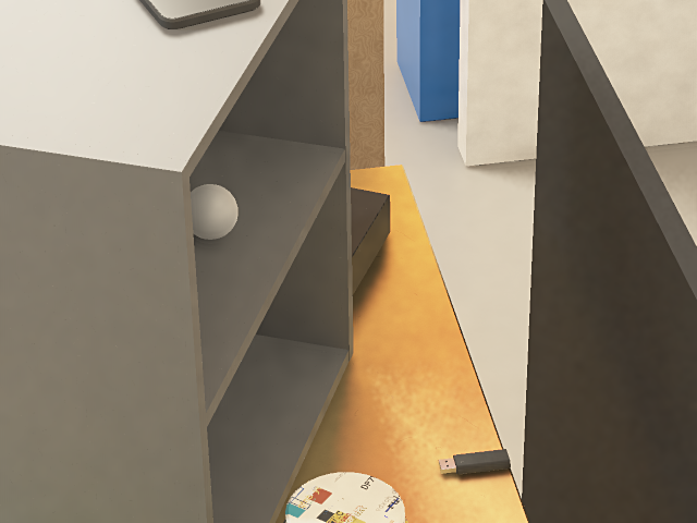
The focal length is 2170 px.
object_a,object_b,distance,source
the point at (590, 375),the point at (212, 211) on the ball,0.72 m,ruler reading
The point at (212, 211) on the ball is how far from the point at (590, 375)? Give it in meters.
0.72 m

